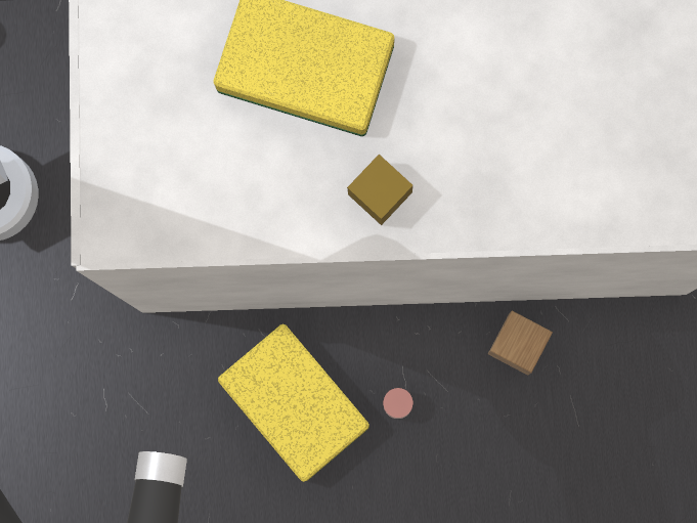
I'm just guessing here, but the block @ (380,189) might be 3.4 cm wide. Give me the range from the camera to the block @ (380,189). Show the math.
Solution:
Actual size ≈ 3.3 cm
Edge pixels: (361, 172), (398, 207)
Size in pixels = √((398 − 361)² + (207 − 172)²) = 51 px
Focal length ≈ 1660 px
Depth = focal length × actual size ÷ size in pixels = 1660 × 3.3 ÷ 51 = 107.4 cm
